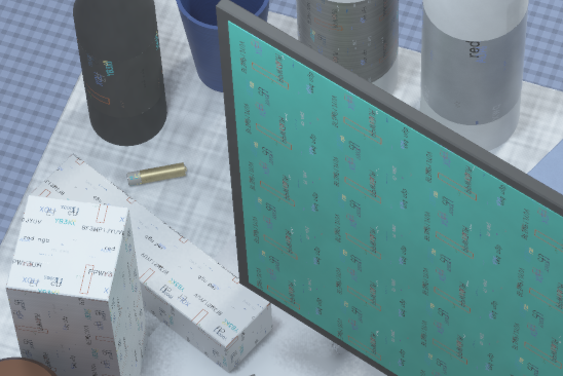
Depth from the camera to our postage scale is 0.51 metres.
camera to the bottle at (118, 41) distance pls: About 2.06 metres.
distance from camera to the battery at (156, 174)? About 2.15 metres.
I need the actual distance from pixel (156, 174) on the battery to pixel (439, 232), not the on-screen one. About 0.47 metres.
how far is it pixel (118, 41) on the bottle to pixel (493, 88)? About 0.28 metres.
